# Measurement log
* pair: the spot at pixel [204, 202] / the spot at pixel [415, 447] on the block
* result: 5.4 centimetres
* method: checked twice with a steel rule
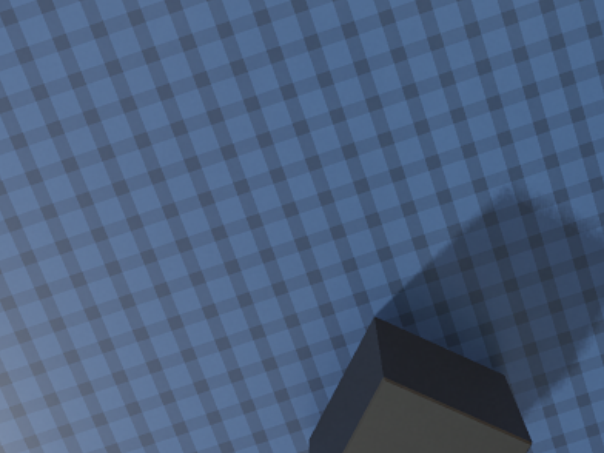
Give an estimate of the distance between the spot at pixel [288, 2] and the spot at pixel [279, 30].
0.5 centimetres.
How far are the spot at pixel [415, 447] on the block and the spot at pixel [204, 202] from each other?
5.4 centimetres.
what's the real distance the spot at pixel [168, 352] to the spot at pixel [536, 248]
6.7 centimetres.
